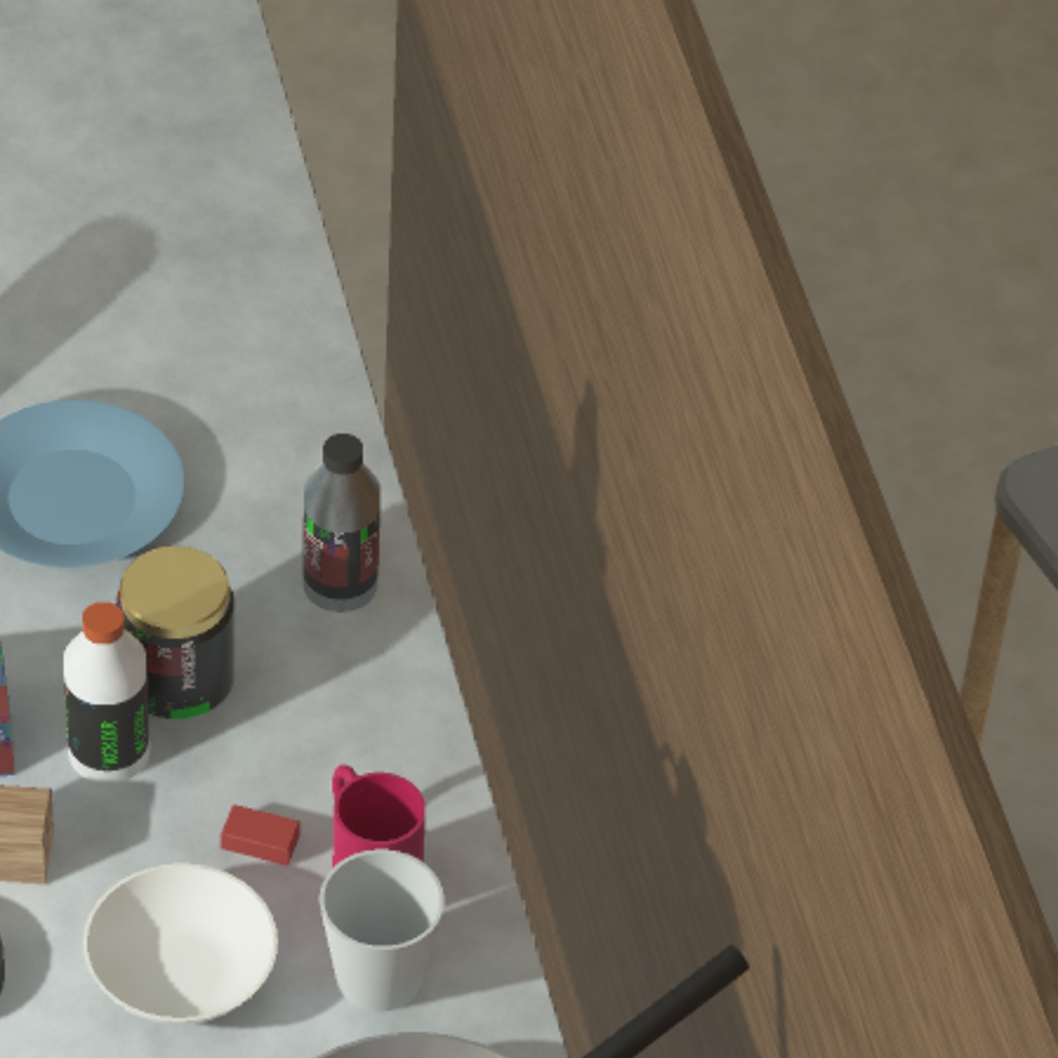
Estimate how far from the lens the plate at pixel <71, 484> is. About 3.47 m
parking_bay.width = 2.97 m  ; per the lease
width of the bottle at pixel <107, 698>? About 0.06 m
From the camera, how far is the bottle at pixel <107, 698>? About 3.21 m
